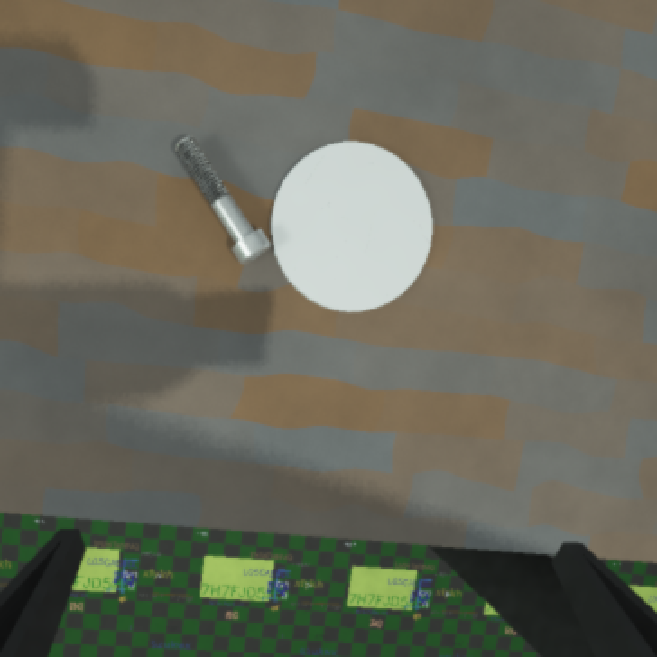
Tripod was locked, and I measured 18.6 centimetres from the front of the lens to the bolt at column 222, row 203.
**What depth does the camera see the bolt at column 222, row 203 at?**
18.6 centimetres.

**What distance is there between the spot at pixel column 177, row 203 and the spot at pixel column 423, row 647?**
104.7 centimetres.

